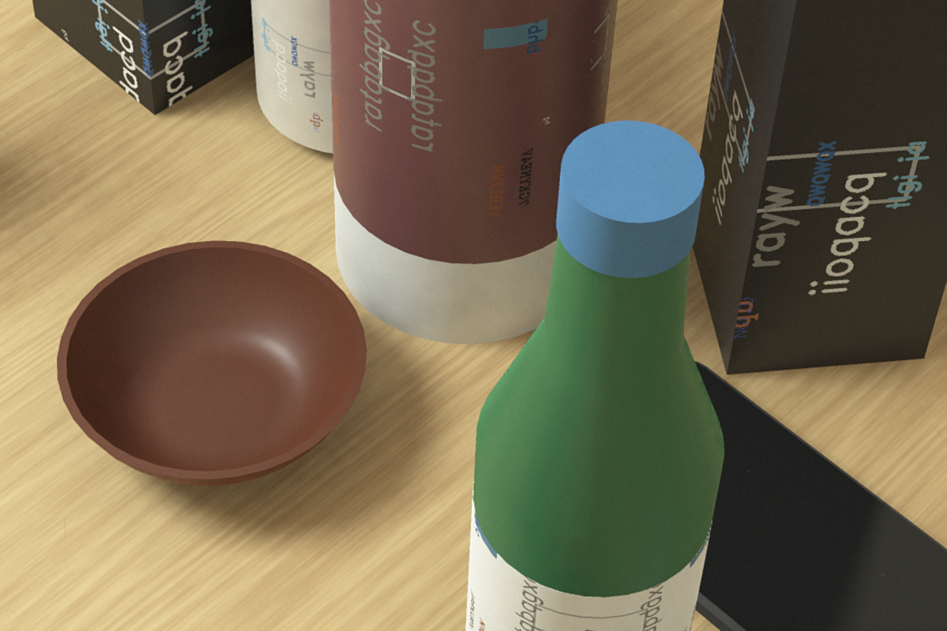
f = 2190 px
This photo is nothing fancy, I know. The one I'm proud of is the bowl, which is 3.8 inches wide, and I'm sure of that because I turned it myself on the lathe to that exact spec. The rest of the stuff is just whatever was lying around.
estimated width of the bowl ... 3.8 inches
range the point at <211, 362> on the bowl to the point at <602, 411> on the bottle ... 9.8 inches
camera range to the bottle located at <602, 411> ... 19.3 inches
